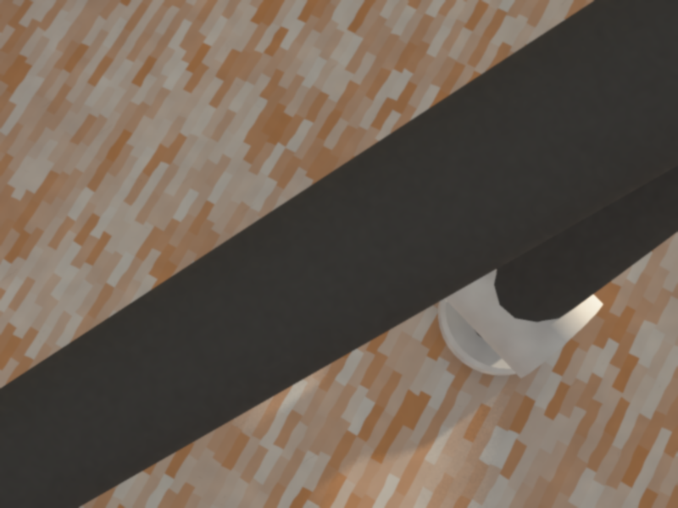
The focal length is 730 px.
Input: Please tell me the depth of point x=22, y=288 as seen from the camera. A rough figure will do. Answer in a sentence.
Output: Seen from the camera, point x=22, y=288 lies at a depth of 66 cm.
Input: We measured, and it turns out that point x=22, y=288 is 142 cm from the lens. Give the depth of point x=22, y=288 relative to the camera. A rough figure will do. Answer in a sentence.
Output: Measured from the camera, point x=22, y=288 is 142 cm away.
